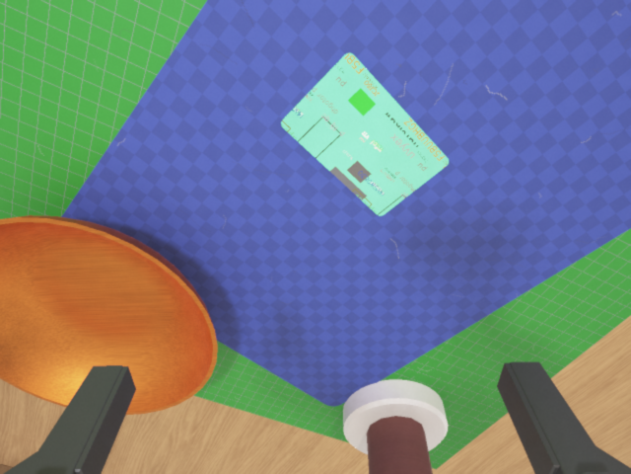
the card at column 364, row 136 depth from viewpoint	9.6 inches
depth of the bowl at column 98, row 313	12.8 inches
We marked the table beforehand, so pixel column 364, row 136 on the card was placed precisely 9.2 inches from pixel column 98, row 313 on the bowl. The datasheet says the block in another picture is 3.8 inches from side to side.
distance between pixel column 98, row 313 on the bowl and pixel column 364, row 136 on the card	9.2 inches
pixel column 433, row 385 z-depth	14.2 inches
